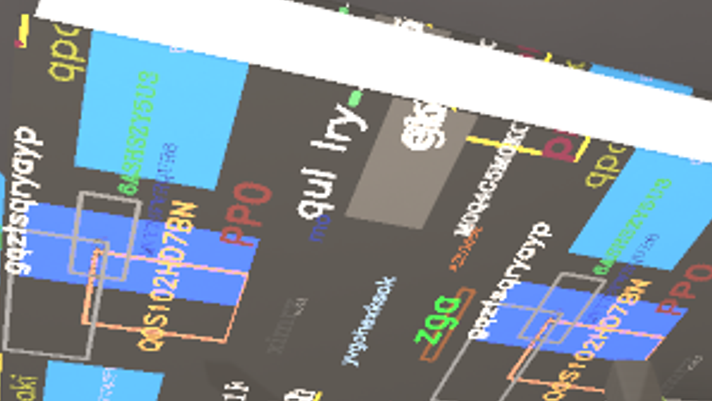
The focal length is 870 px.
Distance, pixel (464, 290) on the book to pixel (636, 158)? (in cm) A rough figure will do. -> 4 centimeters
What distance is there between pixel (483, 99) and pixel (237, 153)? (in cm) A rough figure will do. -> 4 centimeters
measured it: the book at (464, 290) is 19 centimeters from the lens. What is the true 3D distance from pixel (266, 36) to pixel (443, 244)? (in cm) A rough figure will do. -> 6 centimeters
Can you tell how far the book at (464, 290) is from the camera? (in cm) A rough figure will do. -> 19 centimeters
